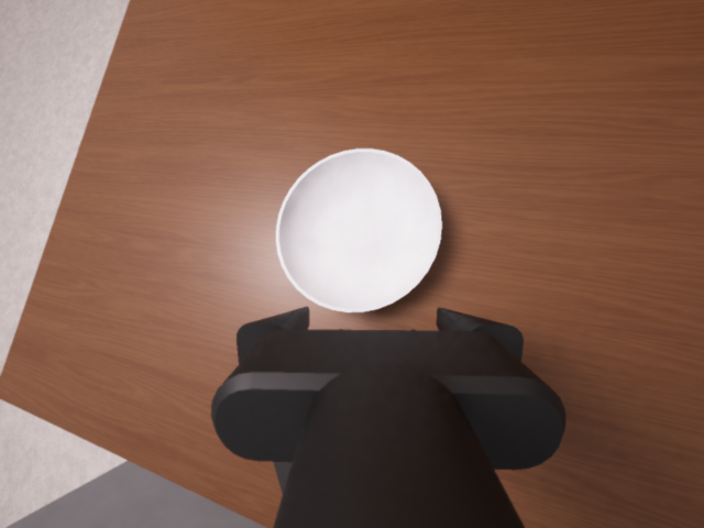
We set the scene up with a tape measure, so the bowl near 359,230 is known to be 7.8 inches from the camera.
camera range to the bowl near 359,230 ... 7.8 inches
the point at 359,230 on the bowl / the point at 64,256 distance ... 13.2 inches
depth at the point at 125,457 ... 8.5 inches
